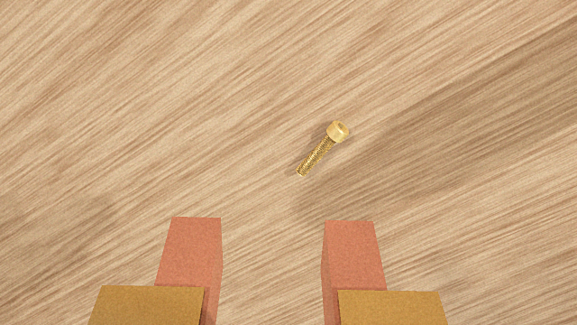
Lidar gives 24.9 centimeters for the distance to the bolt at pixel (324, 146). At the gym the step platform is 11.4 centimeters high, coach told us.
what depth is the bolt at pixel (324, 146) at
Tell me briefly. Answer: 24.9 centimeters.
